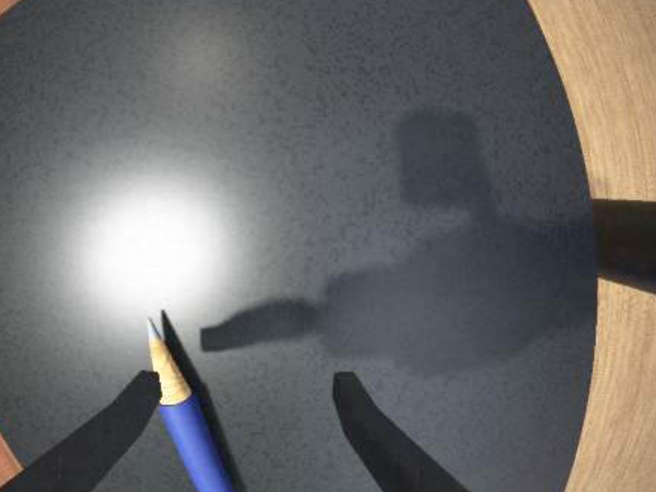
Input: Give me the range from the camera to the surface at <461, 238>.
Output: Approximately 15.7 centimeters.
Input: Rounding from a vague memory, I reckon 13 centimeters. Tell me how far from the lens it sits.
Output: Approximately 15.7 centimeters.
